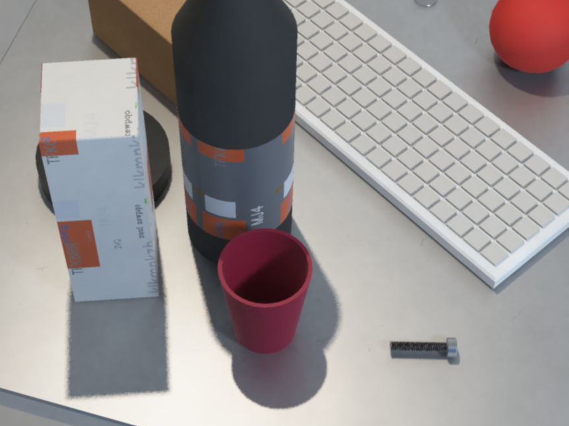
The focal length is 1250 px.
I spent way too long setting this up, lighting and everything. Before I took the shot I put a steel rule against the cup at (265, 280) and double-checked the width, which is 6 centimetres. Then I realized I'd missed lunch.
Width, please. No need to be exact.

6 centimetres

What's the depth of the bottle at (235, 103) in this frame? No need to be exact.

Depth: 81 centimetres.

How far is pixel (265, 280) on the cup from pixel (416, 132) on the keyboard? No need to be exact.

I get 19 centimetres.

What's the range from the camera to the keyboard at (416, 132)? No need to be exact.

The depth is 102 centimetres.

